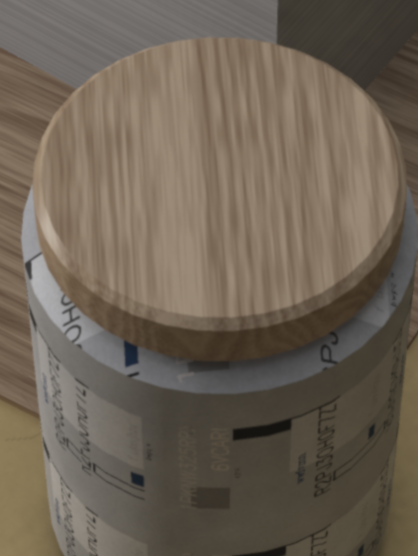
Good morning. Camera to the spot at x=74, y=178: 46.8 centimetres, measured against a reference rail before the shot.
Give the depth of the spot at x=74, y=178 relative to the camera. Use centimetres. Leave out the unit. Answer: 46.8
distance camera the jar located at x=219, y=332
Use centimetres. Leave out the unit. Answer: 45
